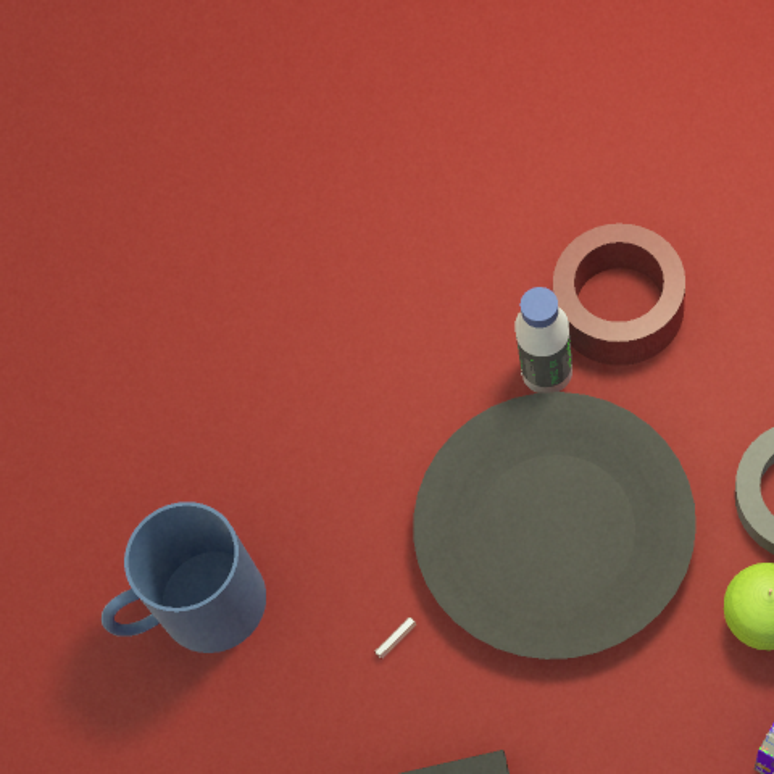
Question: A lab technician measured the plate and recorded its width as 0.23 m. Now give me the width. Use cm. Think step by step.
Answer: Real size = 23.0 cm (as stated)
There's nothing to calculate: the width is 23.0 cm.
